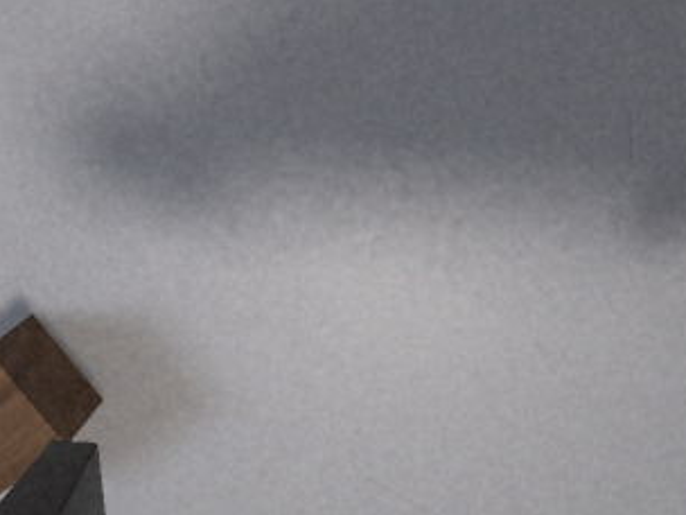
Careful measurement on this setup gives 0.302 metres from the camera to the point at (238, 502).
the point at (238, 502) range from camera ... 0.302 metres
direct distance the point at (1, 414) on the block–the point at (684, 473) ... 0.23 metres
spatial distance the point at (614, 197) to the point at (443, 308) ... 0.065 metres
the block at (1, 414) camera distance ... 0.26 metres
